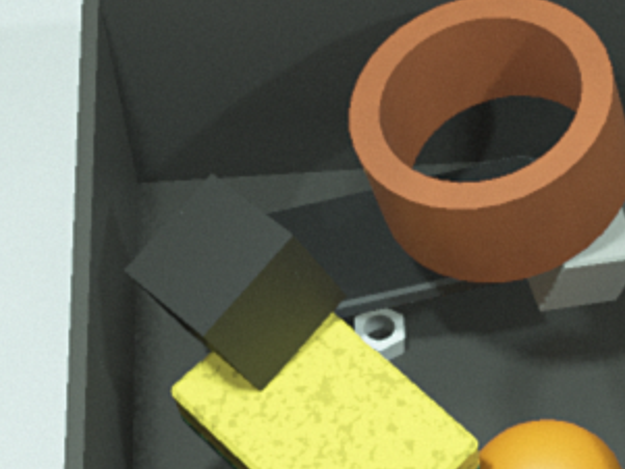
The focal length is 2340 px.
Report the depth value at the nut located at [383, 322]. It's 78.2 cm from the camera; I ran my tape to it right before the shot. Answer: 78.2 cm
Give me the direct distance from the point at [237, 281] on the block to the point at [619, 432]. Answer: roughly 15.4 cm
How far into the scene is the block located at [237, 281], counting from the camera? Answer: roughly 67.4 cm
